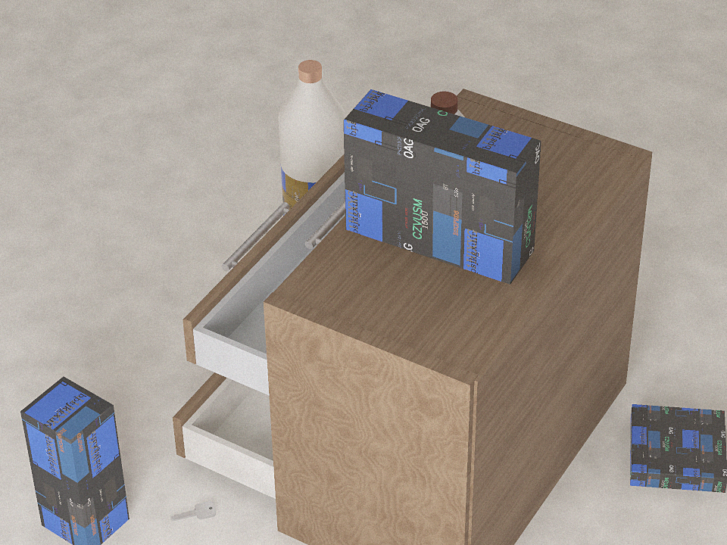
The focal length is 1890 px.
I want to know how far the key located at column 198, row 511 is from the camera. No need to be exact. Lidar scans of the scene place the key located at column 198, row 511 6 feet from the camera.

6 feet.

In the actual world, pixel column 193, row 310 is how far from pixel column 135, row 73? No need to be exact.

2 feet.

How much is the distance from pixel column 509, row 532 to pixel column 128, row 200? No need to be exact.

2 feet.

